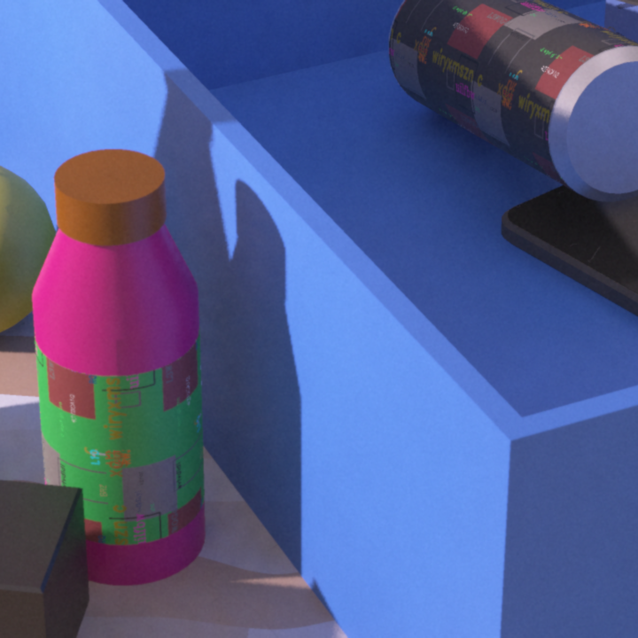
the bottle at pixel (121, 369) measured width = 45 mm
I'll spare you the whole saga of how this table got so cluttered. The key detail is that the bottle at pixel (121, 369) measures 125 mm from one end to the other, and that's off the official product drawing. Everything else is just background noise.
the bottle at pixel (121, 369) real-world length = 125 mm
